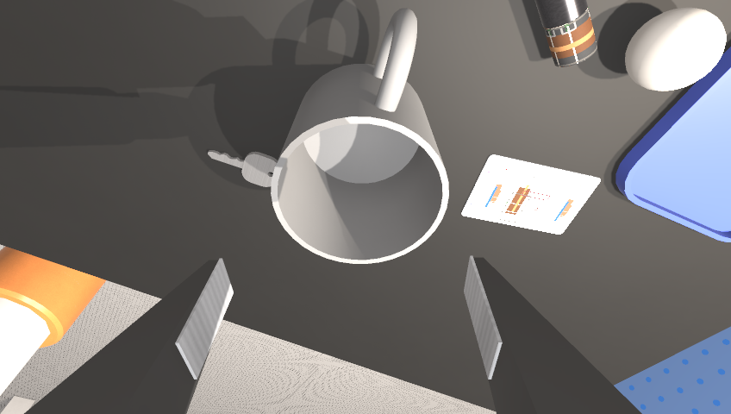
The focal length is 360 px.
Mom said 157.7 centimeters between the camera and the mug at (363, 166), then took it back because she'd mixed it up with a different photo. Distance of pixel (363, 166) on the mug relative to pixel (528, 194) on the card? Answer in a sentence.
Pixel (528, 194) on the card and pixel (363, 166) on the mug are 12.4 centimeters apart.
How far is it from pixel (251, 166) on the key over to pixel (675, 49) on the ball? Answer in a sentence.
The Euclidean distance from pixel (251, 166) on the key to pixel (675, 49) on the ball measures 24.4 centimeters.
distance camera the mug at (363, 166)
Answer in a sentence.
The range from the camera to the mug at (363, 166) is 24.6 centimeters.
